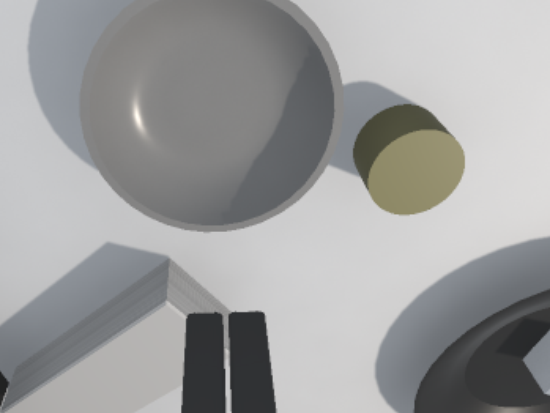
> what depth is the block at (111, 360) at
20.7 cm.
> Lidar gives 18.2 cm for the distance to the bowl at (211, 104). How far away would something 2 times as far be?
36.4 cm.
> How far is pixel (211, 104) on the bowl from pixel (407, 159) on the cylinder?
6.9 cm.
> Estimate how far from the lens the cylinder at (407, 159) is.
18.2 cm.
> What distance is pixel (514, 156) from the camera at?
21.4 cm.
